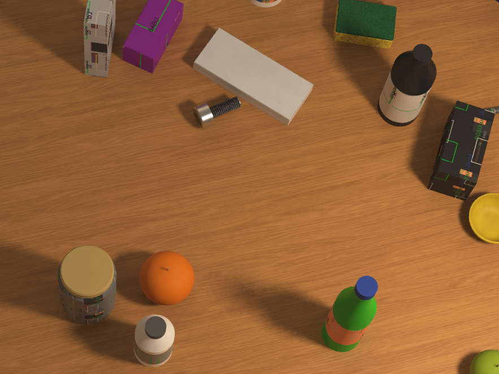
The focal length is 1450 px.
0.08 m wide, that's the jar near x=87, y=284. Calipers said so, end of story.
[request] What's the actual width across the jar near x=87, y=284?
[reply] 0.08 m
